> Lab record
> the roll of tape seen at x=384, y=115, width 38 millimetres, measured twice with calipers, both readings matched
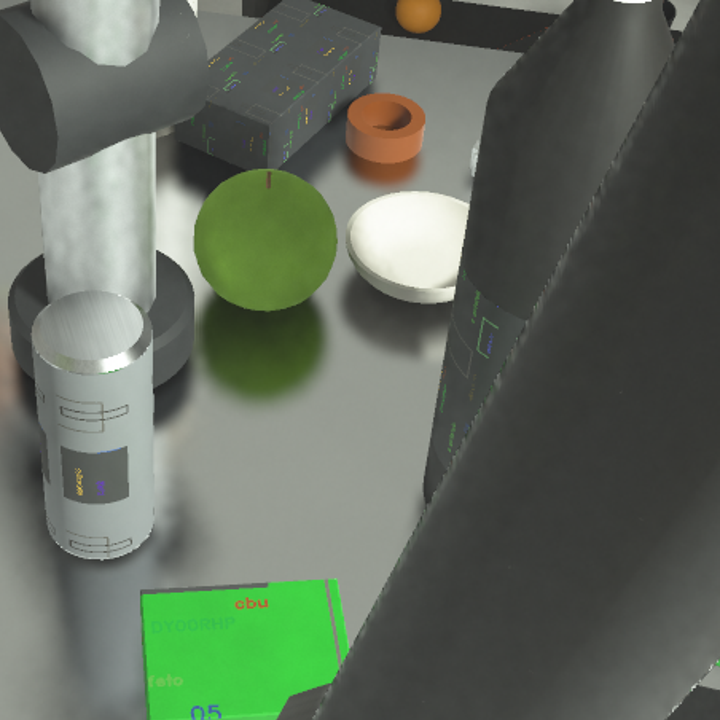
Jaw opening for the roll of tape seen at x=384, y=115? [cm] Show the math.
True size = 3.8 cm (as stated)
So the width is 3.8 cm.
